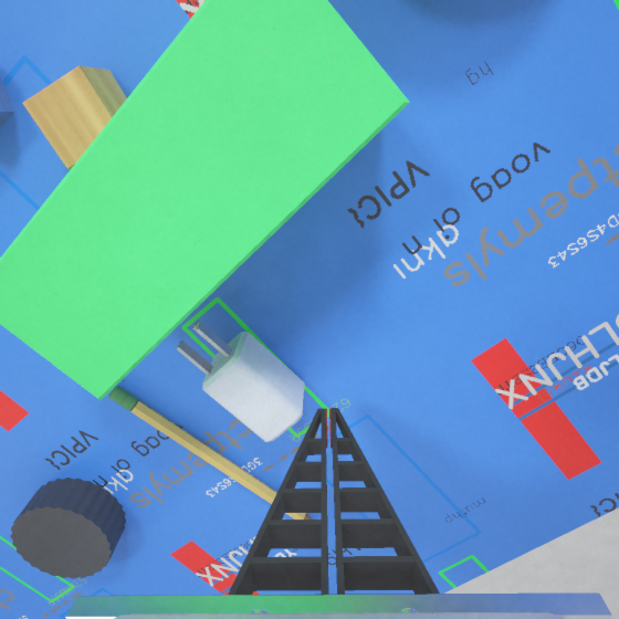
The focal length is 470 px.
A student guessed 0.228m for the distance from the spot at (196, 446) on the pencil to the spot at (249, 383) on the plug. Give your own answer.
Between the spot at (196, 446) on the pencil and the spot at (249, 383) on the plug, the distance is 0.067m.
